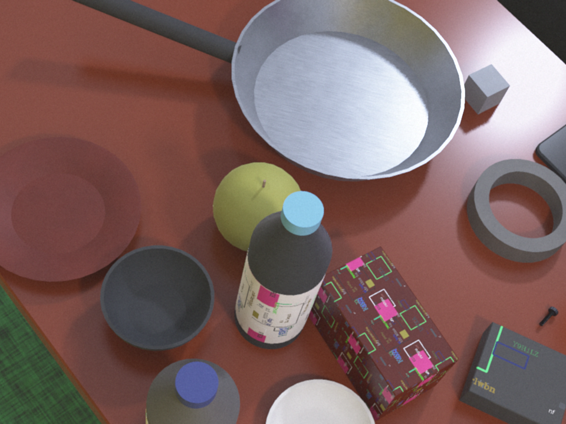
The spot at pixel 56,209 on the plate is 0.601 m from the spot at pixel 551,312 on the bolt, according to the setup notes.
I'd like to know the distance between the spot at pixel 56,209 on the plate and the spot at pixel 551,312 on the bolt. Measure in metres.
0.601

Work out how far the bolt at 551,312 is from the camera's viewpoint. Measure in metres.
1.111

